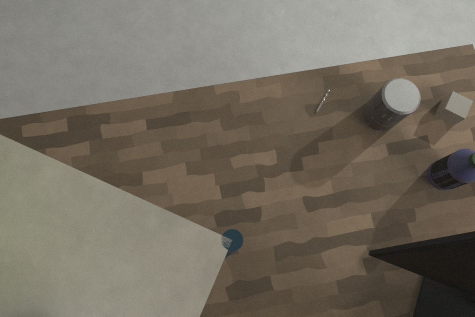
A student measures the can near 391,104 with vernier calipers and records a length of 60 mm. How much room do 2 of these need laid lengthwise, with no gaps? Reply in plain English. Going by the figure you gave, it's 120 mm.
